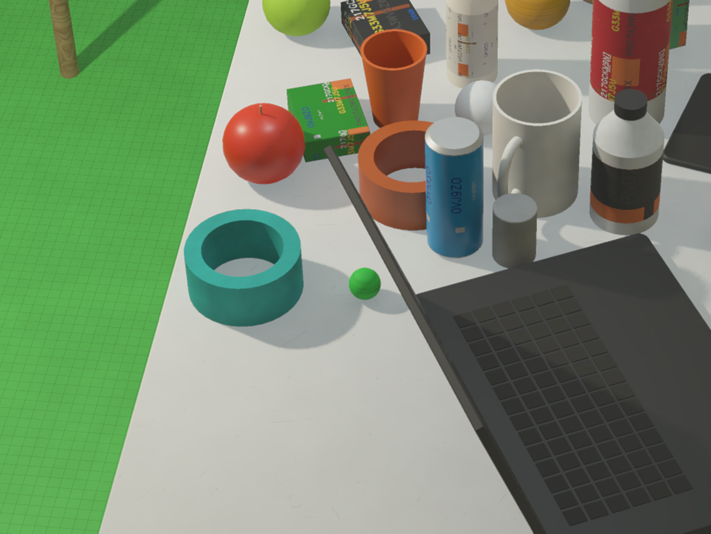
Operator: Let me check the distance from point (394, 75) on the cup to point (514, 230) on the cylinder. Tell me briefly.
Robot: About 0.22m apart.
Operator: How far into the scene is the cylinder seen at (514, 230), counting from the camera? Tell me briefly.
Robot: Somewhere near 2.03m.
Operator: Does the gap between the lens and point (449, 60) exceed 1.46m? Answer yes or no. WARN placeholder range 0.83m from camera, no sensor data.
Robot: Yes
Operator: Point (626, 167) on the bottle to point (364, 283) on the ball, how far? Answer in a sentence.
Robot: That's roughly 0.26m.
